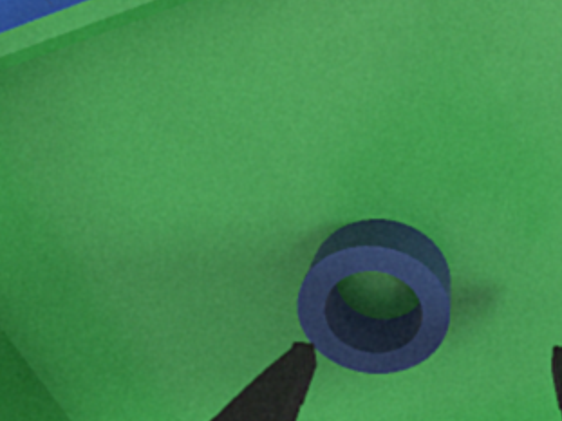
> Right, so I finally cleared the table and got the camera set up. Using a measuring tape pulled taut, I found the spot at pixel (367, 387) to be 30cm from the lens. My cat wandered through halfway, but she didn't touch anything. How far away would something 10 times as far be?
It works out to 300cm.
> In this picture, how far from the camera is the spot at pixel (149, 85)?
The camera is 26cm from the spot at pixel (149, 85).
